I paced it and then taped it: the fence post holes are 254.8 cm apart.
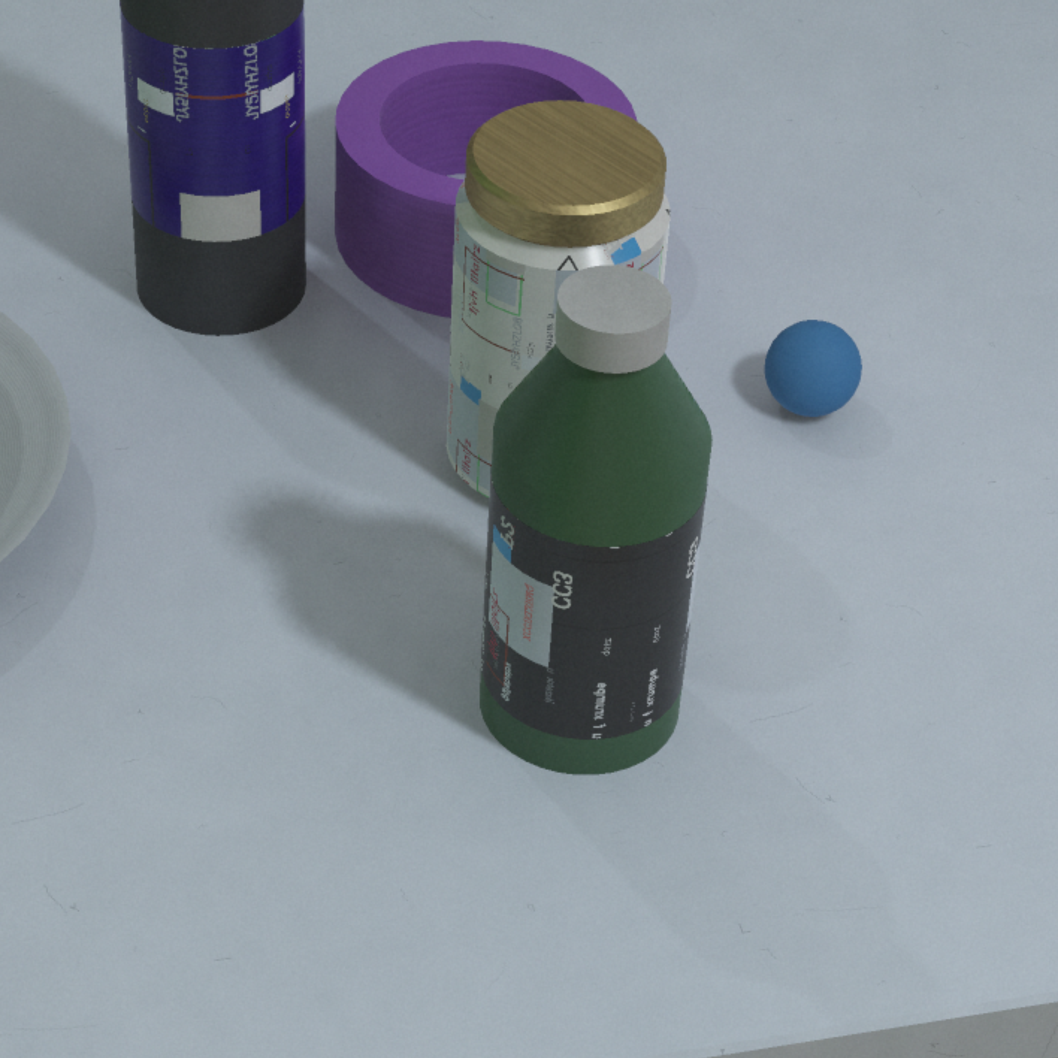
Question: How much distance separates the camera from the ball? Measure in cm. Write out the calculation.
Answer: True size: about 3.1 cm
Edges: (778, 402), (846, 334)
Size in pixels = sqrt((846 - 778)^2 + (402 - 334)^2) = 96 px
Focal length: about 2700 px
Depth = focal length * true size / size in pixels = 2700 * 3.1 / 96 = 87.2 cm
